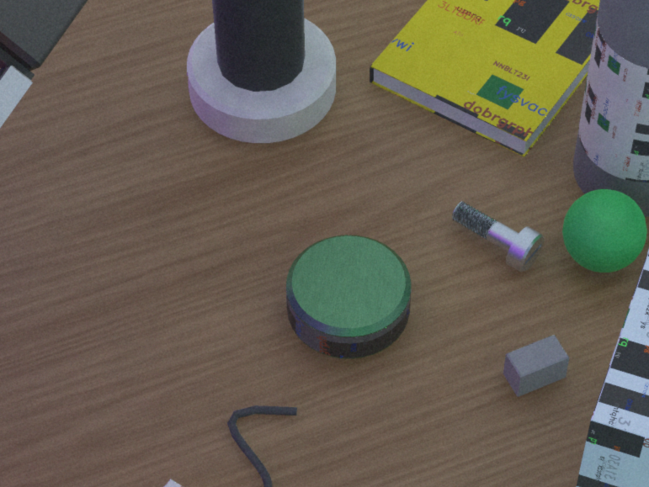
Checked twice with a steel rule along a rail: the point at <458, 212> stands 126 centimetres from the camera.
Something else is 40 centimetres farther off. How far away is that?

166 centimetres

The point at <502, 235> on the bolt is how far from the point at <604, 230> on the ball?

7.5 centimetres

